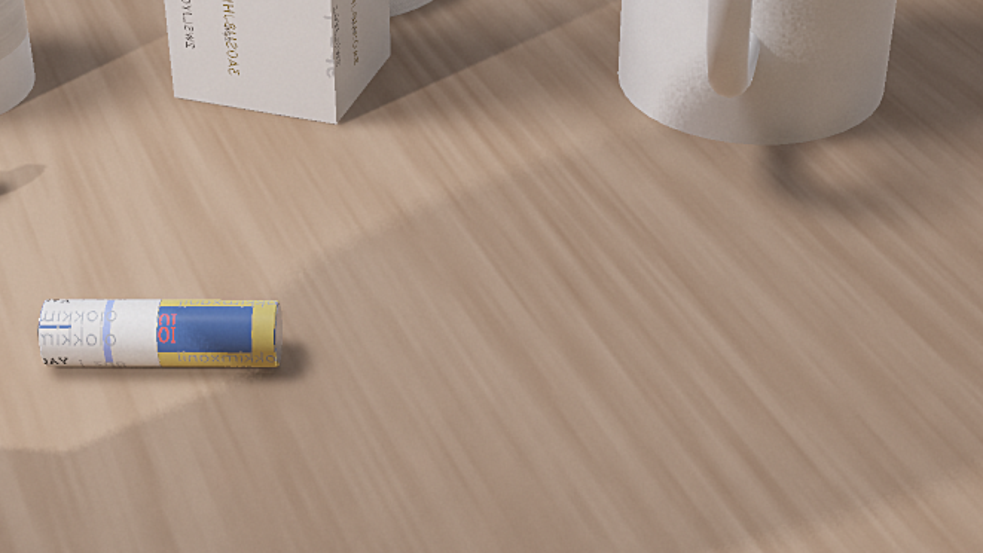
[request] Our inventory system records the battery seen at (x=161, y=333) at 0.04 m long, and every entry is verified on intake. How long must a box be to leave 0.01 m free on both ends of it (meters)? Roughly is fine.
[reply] 0.06 m
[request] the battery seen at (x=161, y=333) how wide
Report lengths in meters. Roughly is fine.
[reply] roughly 0.01 m
